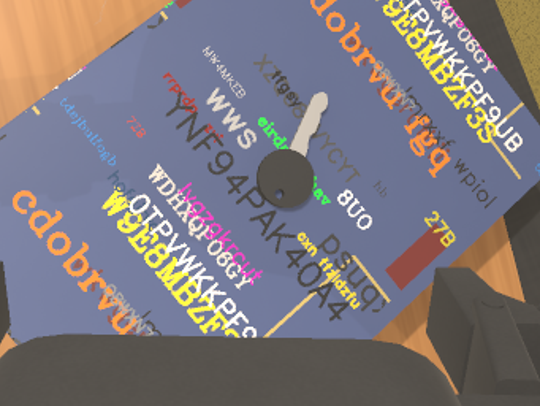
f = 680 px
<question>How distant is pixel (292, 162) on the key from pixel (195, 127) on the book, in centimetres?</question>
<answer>4.2 cm</answer>
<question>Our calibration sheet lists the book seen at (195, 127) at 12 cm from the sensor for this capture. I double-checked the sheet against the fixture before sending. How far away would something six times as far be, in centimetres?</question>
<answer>72 cm</answer>
